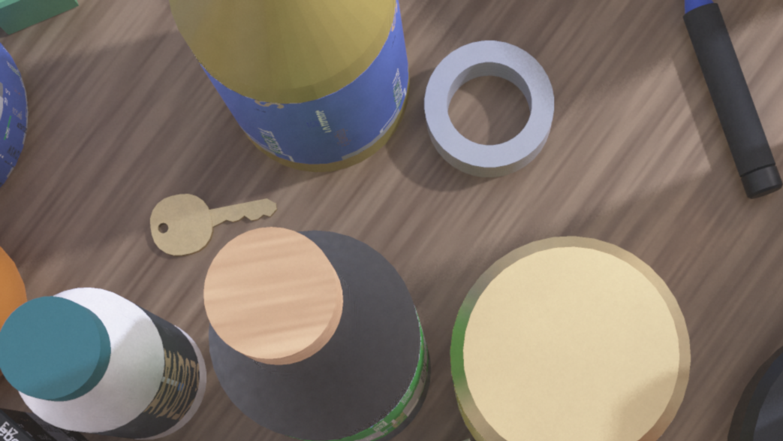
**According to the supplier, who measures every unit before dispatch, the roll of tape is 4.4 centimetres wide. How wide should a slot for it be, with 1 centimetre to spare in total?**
5.4 centimetres.

